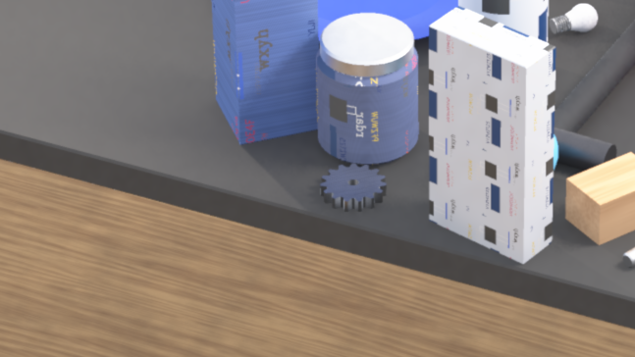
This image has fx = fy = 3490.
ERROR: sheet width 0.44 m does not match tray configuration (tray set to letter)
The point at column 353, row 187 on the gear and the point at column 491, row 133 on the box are 0.16 m apart.
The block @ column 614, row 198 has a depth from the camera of 2.69 m.
